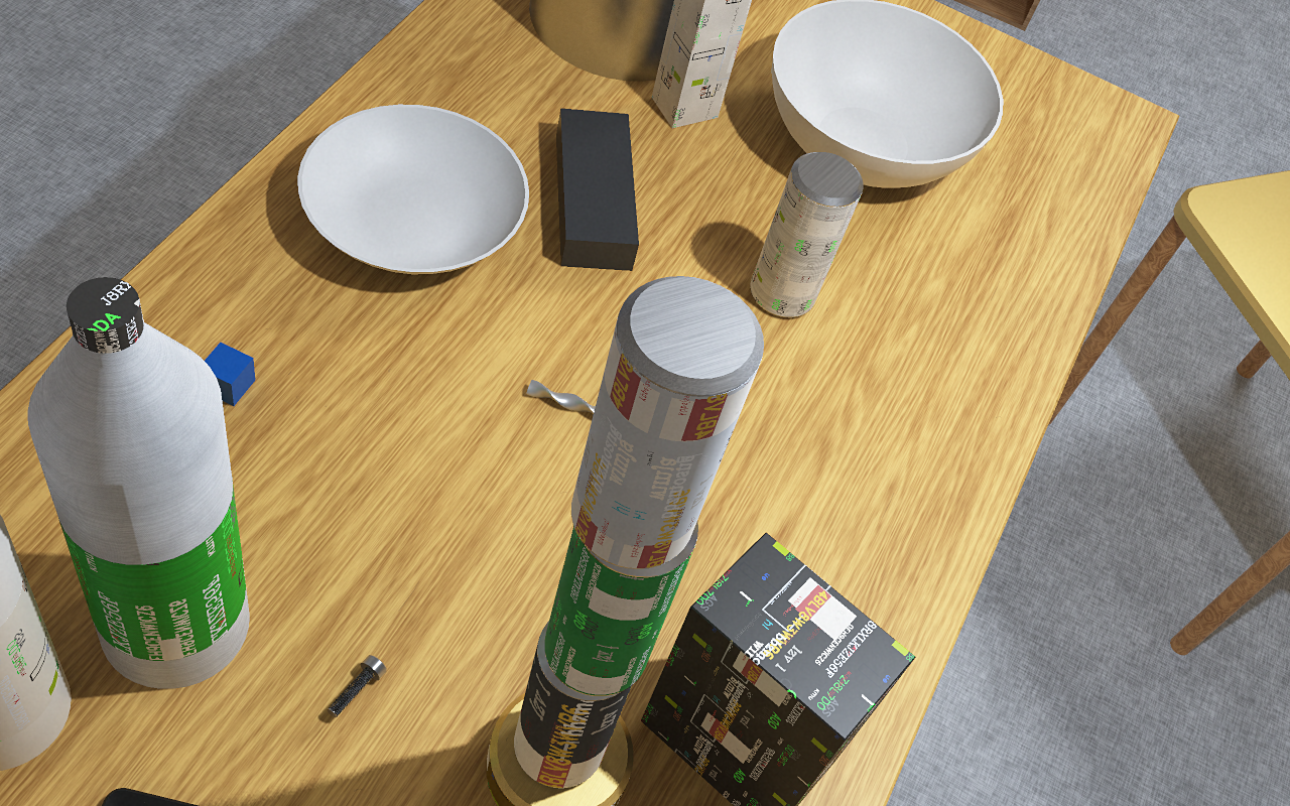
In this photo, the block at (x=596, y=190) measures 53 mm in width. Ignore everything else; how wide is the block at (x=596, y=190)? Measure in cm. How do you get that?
Real size = 5.3 cm (your figure)
Answer: 5.3 cm
